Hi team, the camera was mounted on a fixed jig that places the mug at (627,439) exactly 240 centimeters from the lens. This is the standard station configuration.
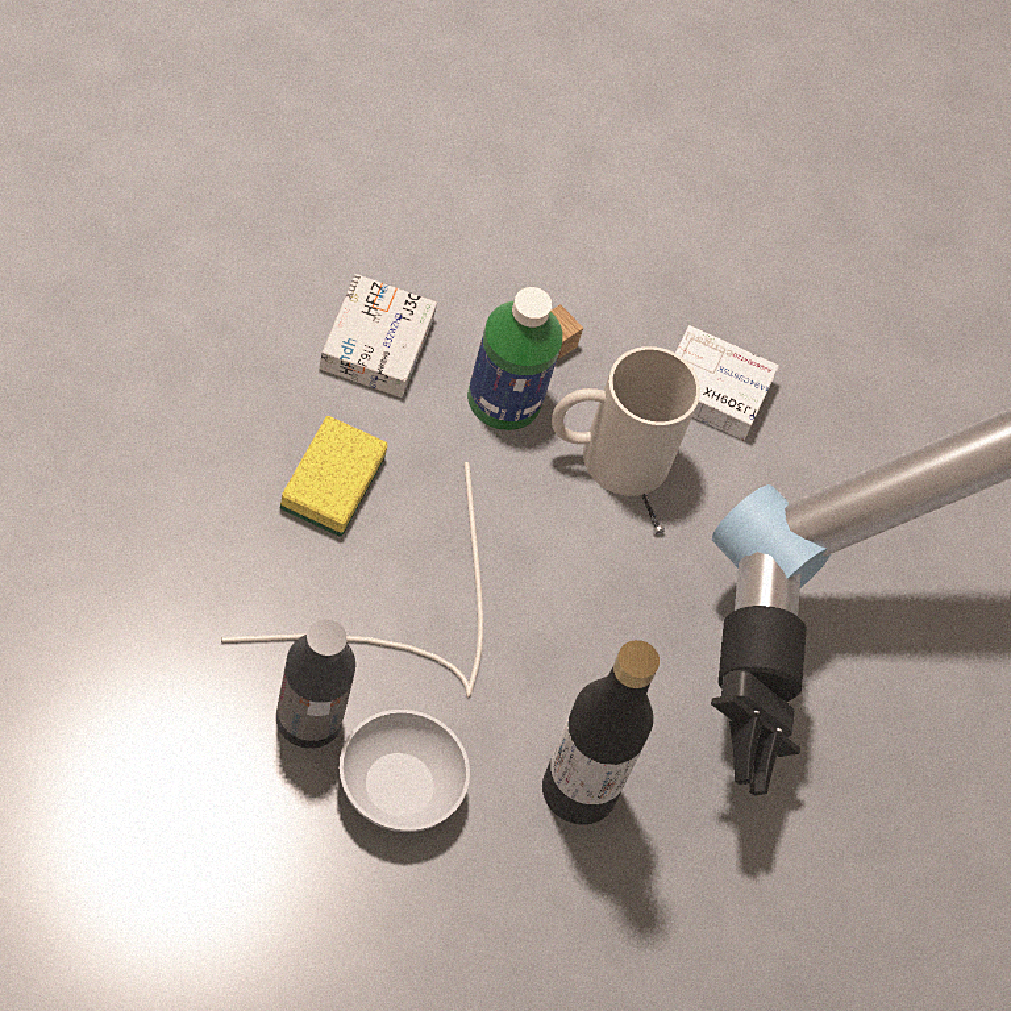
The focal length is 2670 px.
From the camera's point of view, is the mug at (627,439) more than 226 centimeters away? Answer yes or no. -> Yes.
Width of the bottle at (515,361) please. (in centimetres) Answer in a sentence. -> The width across the bottle at (515,361) works out to 7 centimeters.
